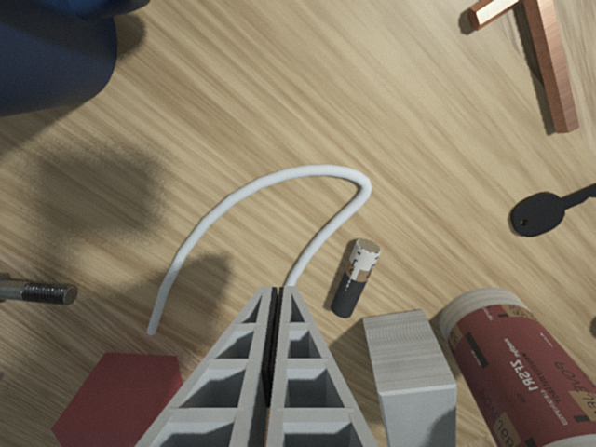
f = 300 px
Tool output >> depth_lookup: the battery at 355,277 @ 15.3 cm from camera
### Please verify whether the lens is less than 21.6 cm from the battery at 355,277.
yes

